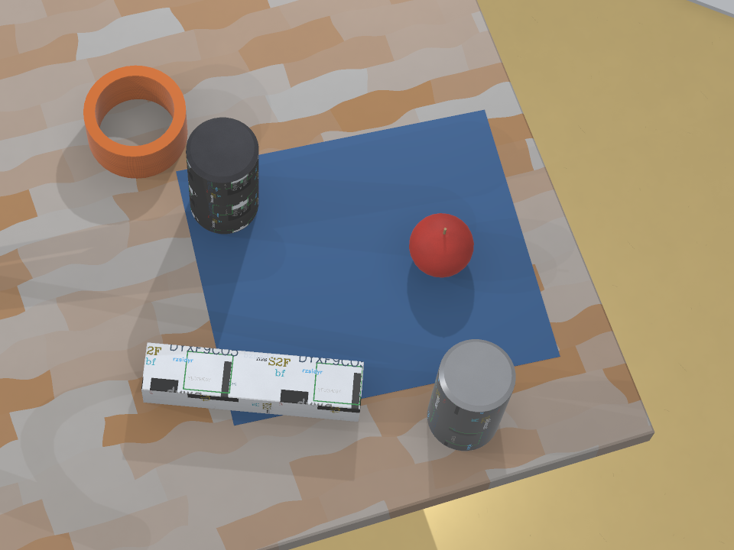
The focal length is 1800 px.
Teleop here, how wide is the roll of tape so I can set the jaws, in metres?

0.1 meters.

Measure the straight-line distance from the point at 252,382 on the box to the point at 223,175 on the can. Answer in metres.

0.19 meters.

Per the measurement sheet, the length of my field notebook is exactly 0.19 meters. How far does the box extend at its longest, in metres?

0.2 meters.

